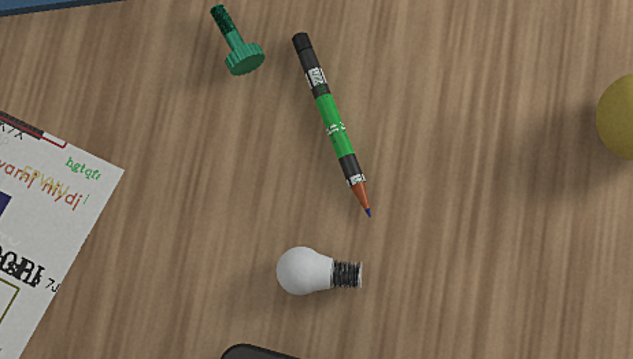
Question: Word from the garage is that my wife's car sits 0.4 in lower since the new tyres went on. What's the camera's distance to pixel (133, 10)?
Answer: Approx. 16.1 in.

